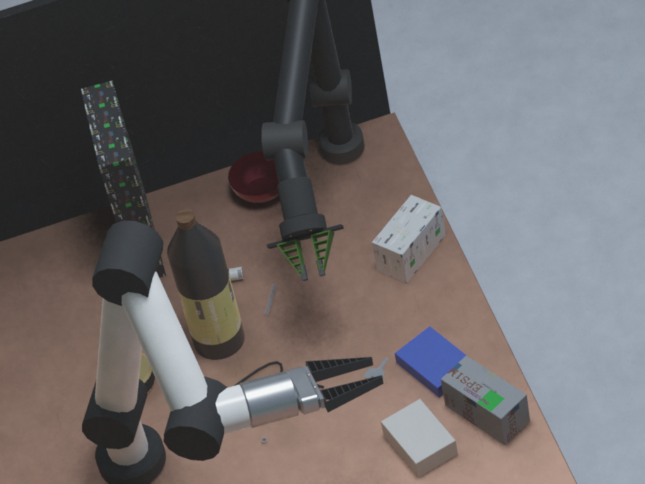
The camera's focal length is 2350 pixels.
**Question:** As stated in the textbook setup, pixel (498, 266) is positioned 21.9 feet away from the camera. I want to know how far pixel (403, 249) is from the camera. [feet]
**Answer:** 17.8 feet

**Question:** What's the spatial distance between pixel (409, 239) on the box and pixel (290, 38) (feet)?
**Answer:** 1.8 feet

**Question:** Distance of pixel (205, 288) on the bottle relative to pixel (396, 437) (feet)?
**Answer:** 1.8 feet

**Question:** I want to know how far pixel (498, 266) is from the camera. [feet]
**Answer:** 21.9 feet

